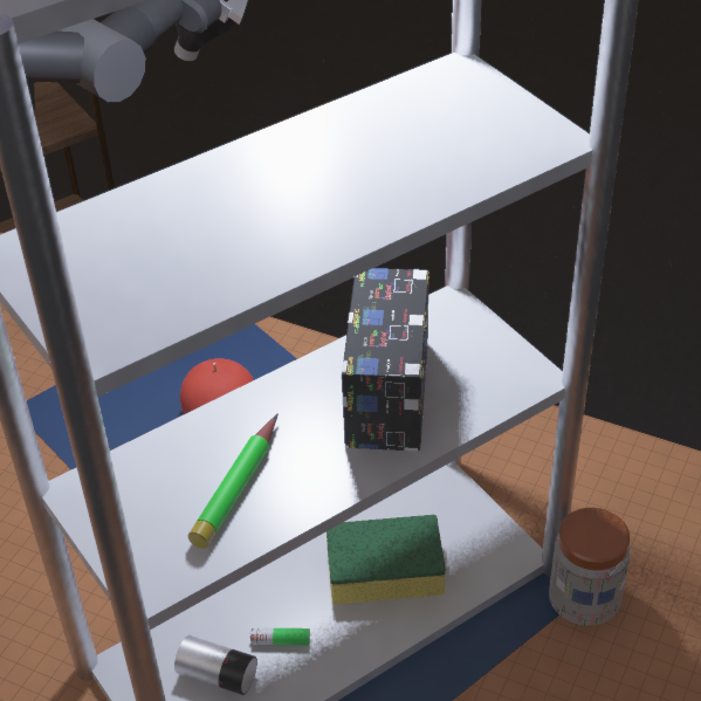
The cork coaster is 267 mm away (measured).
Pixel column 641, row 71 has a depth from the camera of 2945 mm.
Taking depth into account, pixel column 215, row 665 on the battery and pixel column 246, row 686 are 32 mm apart.
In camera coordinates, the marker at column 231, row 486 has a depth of 983 mm.
